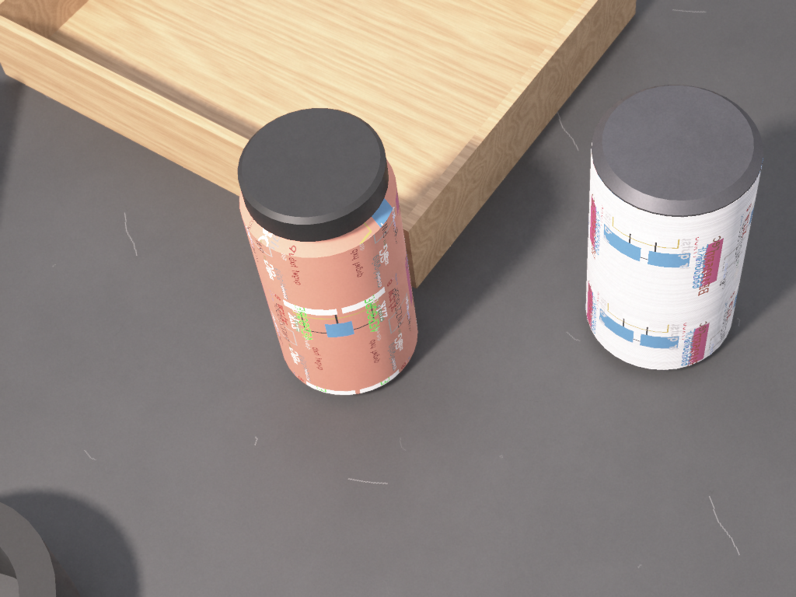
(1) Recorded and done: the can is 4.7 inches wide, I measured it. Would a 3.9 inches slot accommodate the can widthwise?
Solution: No.
